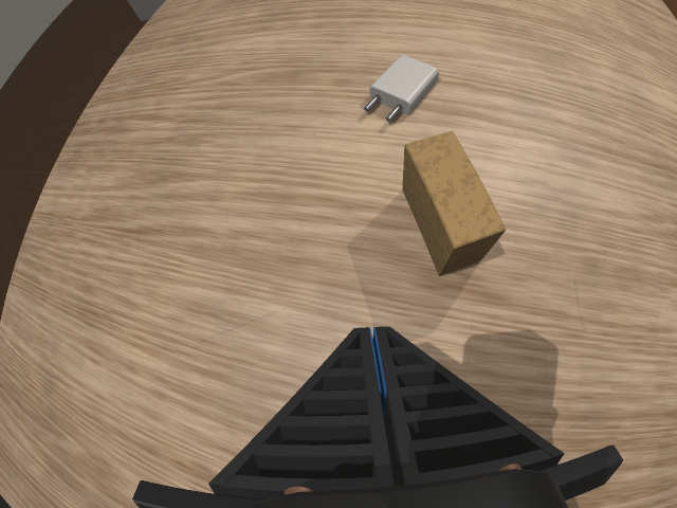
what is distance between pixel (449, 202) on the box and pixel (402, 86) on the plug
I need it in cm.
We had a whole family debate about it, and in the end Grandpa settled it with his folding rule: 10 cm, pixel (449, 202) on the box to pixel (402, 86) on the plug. 10cm.
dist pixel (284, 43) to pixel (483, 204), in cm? 20.8cm.
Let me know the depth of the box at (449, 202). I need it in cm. 12.7cm.
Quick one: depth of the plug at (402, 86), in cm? 18.6cm.
